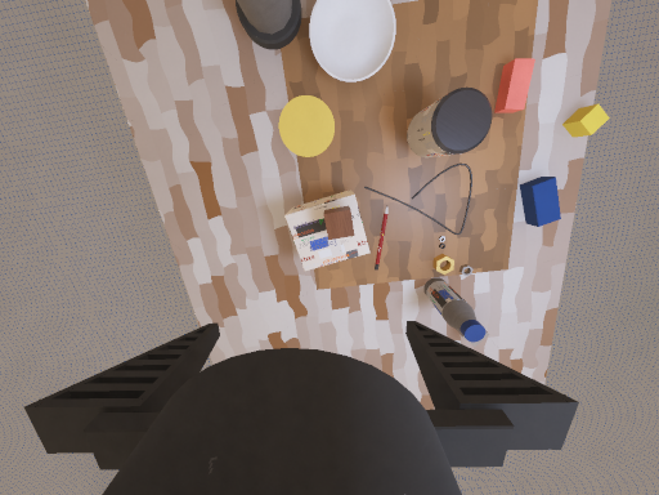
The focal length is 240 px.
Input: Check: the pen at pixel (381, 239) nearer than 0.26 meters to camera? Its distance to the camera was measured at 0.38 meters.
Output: no
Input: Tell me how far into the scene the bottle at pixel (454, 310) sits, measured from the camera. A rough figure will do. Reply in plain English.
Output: The camera is 0.32 meters from the bottle at pixel (454, 310).
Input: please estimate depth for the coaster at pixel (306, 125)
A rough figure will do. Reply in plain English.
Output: The depth is 0.33 meters.
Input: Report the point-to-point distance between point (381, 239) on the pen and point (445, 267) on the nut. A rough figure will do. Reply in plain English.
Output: 0.12 meters
